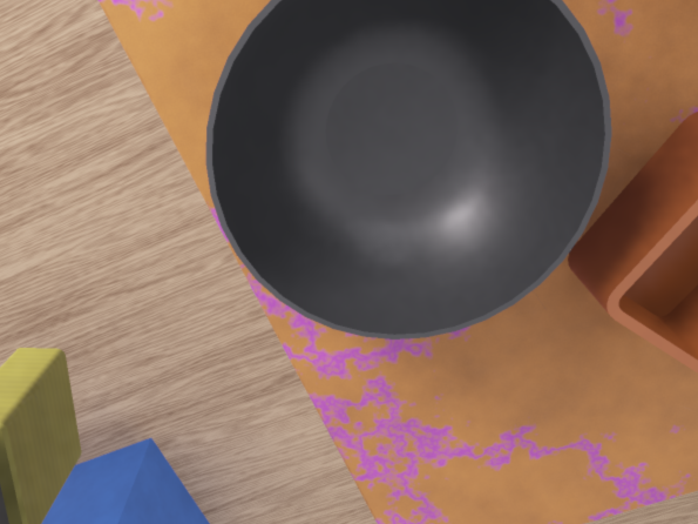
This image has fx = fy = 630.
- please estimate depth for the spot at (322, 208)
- Depth: 14.5 in.
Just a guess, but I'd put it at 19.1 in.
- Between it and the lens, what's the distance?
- About 14.5 in from the camera.
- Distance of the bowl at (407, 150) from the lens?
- The bowl at (407, 150) sits about 14.4 in away.
